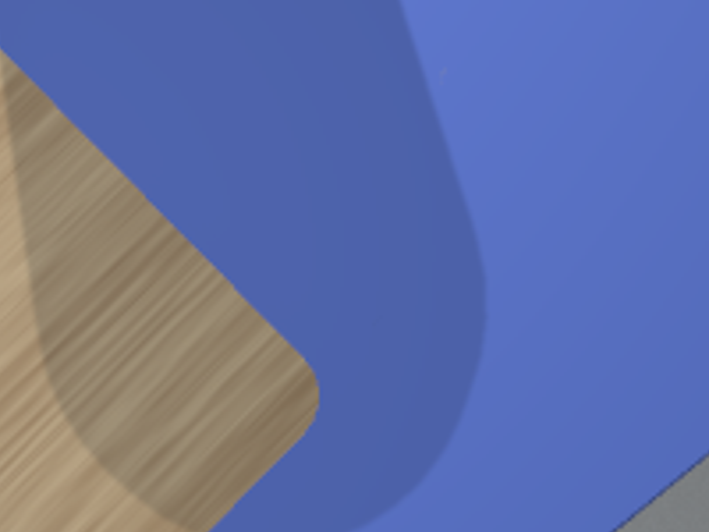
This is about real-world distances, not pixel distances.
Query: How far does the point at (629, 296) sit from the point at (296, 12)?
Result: about 104 millimetres
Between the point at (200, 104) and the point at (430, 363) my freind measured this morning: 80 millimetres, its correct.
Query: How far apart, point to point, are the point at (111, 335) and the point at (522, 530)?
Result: about 107 millimetres
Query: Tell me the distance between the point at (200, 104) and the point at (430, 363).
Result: 80 millimetres
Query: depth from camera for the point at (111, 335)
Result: about 208 millimetres
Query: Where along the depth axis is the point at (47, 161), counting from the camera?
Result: about 204 millimetres
